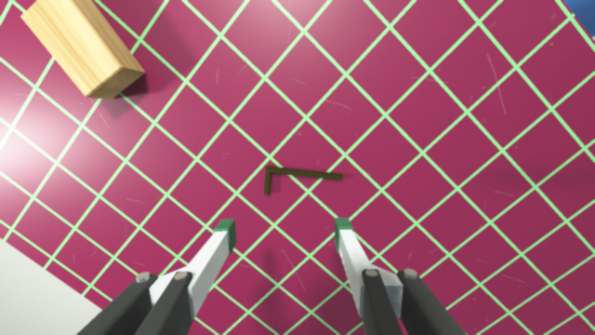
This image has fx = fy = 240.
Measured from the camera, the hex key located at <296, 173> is 9.3 inches away.
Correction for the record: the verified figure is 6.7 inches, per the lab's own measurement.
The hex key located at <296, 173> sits 6.7 inches from the camera.
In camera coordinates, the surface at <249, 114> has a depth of 6.5 inches.
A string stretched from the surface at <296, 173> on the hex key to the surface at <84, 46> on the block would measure 5.8 inches.
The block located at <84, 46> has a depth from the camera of 5.5 inches.
